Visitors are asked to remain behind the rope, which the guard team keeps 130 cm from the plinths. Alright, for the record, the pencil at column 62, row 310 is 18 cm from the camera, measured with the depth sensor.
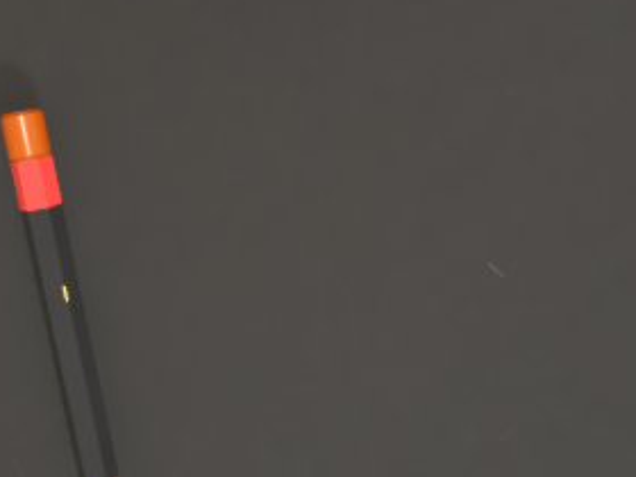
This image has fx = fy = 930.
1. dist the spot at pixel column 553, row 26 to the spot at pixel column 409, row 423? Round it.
Approximately 9 cm.
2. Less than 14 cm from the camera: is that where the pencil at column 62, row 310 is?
No.
